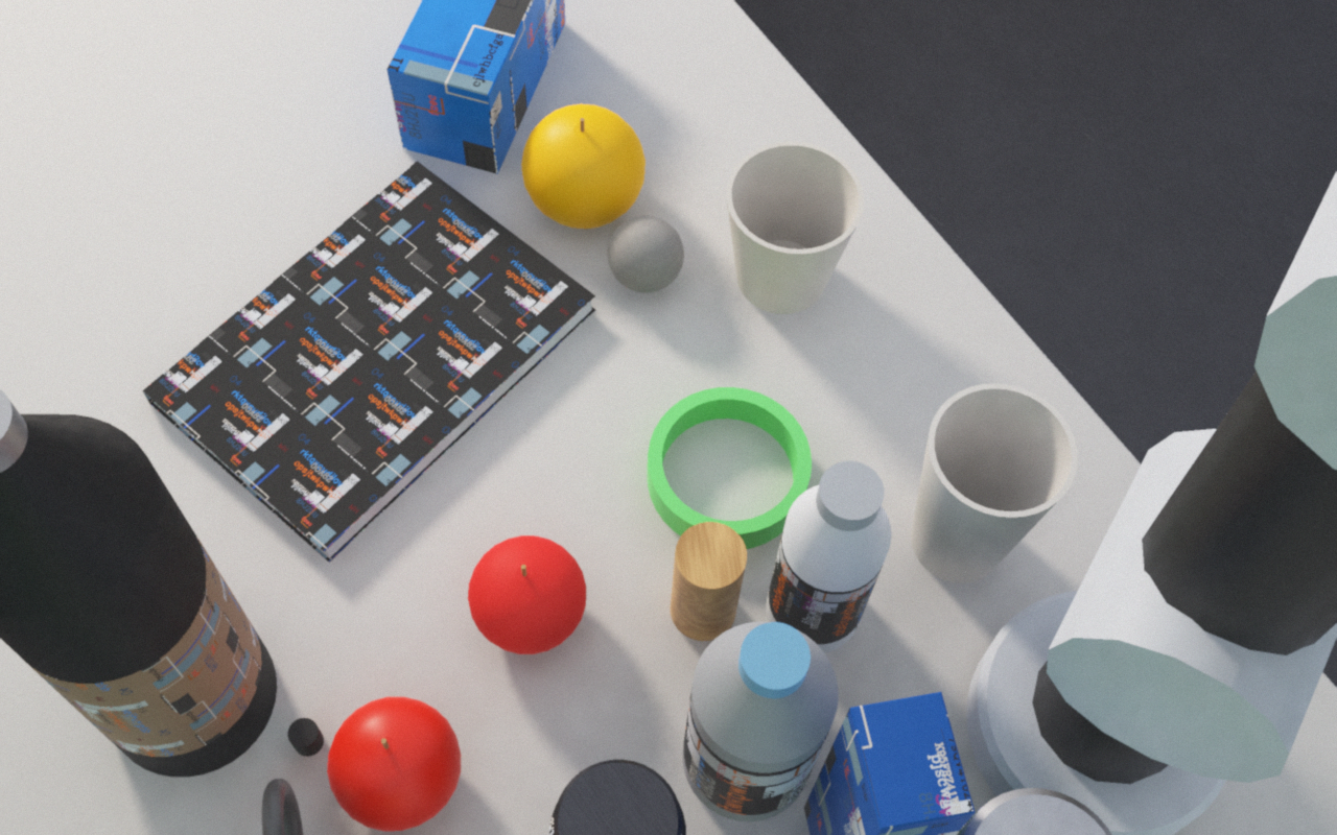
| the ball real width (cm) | 4.4 |
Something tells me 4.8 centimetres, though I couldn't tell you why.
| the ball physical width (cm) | 4.4 |
